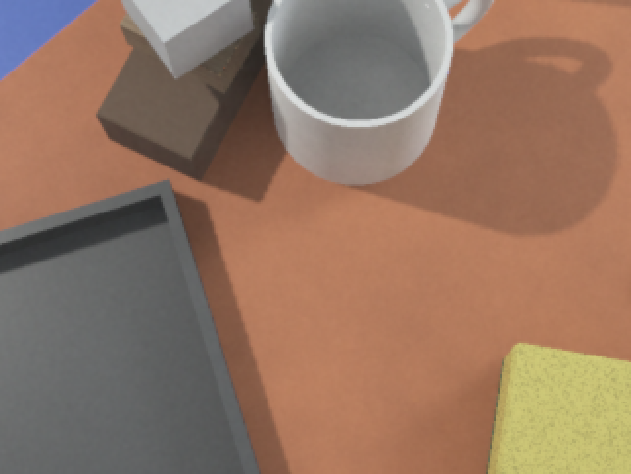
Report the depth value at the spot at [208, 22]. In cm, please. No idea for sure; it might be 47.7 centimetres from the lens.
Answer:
52.7 centimetres
